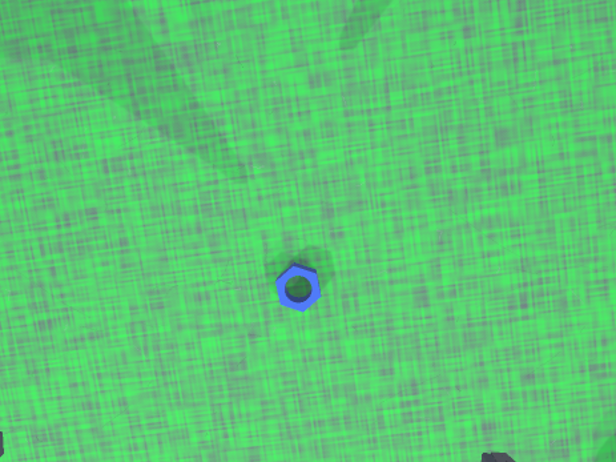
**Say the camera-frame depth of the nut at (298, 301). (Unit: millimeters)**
The depth is 193mm.

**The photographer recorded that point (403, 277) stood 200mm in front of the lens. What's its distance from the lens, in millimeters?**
200mm from the camera.

